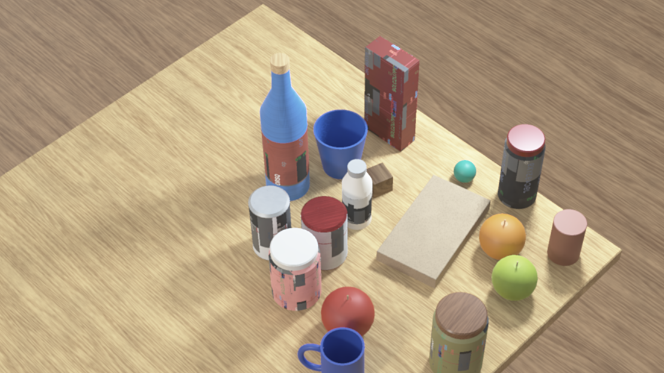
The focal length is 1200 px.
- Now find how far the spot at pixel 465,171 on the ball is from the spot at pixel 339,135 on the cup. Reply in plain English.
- Approximately 0.8 feet.
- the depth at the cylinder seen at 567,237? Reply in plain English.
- 6.2 feet.
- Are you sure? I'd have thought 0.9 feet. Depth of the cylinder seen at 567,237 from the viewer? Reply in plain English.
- Looks like 6.2 feet.
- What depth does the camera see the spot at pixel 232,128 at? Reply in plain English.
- Depth: 7.1 feet.
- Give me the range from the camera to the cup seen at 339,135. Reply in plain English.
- The camera is 6.9 feet from the cup seen at 339,135.
